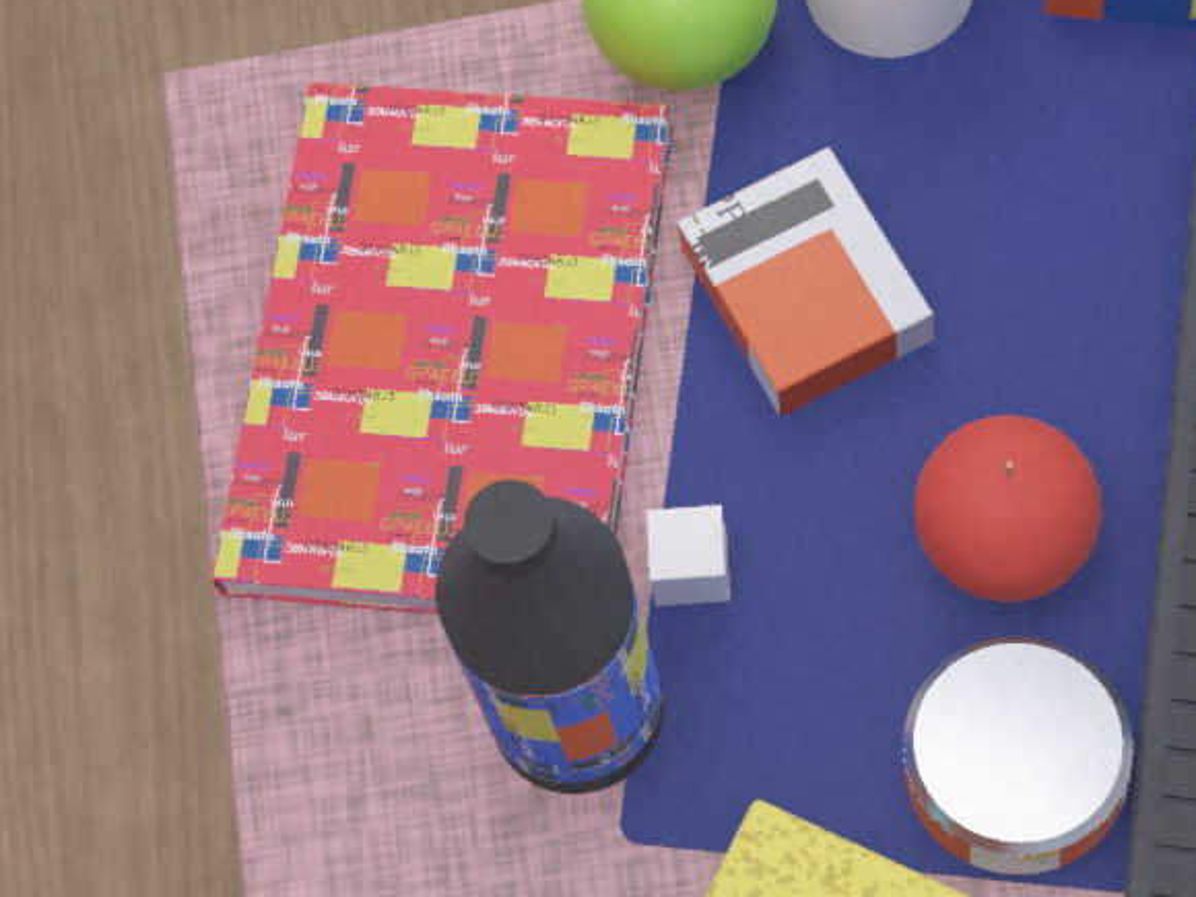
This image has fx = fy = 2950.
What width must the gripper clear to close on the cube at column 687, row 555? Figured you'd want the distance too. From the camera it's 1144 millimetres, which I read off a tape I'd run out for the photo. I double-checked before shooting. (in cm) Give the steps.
Depth = 114.4 cm (as stated)
Opposite edges: (650, 558), (727, 552)
Size in the image = √((727 - 650)² + (558 - 552)²) = 77 px
Actual size = depth × size in the image / focal length = 114.4 × 77 / 2950 = 3.0 cm
